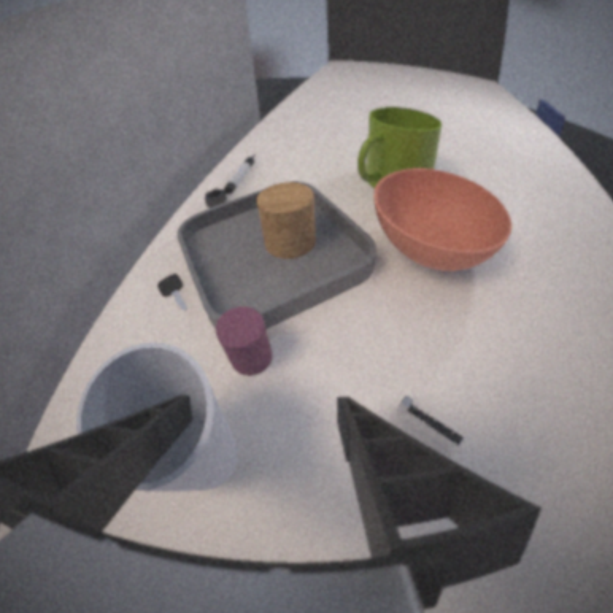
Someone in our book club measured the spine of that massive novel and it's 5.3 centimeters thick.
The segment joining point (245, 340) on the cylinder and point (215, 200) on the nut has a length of 23.2 centimeters.
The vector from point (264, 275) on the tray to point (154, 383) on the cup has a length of 15.4 centimeters.
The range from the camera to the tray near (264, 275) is 29.5 centimeters.
